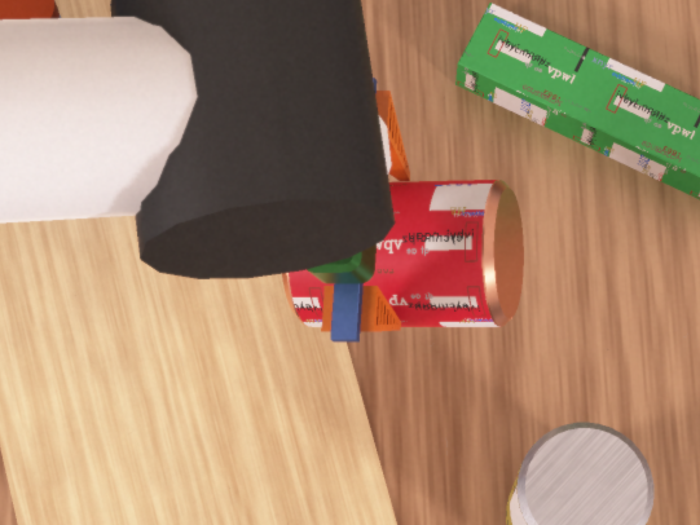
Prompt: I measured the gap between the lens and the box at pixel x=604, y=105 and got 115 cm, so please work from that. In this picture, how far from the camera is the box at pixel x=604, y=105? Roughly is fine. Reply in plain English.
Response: 115 cm.

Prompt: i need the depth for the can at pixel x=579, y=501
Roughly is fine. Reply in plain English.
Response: 102 cm.

